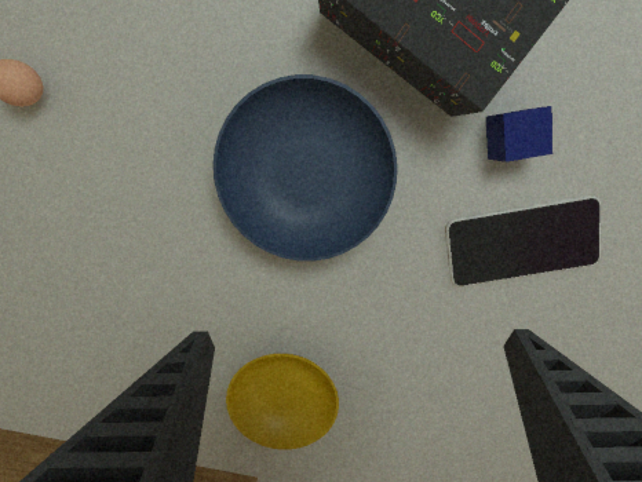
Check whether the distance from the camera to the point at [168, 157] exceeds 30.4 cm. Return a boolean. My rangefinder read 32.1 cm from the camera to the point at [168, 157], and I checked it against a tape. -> true
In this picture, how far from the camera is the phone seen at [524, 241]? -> ~32.1 cm
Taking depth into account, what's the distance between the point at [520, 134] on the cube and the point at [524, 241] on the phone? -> ~9.8 cm
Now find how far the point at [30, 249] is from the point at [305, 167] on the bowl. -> ~25.7 cm
